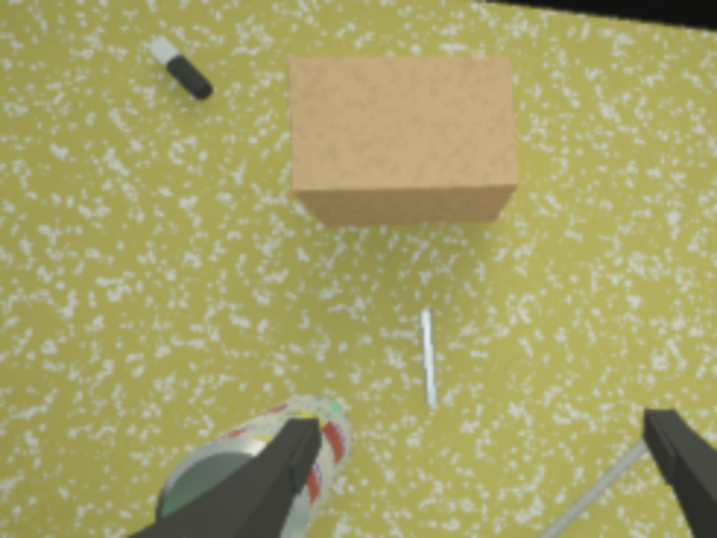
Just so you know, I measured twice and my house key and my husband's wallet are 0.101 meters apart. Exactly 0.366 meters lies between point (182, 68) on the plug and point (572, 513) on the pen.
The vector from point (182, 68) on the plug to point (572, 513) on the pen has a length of 0.366 meters.
